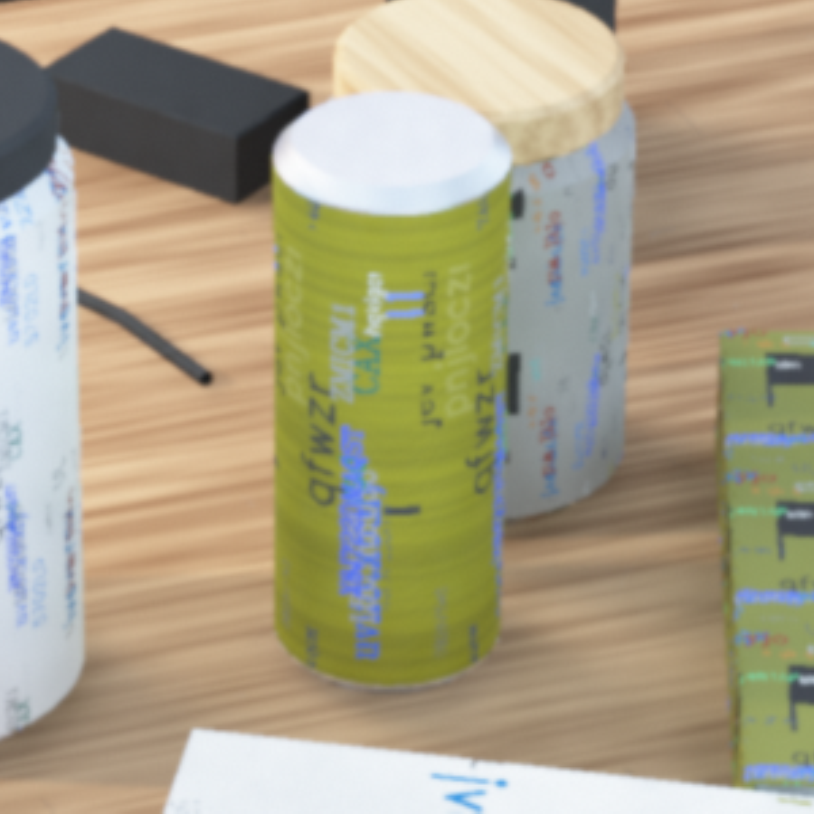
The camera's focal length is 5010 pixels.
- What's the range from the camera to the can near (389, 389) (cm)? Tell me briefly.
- It's 112 cm away.
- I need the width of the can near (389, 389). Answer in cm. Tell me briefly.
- 5.2 cm or so.
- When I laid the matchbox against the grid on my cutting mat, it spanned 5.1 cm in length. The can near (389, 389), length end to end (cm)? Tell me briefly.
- It comes to about 14 cm.
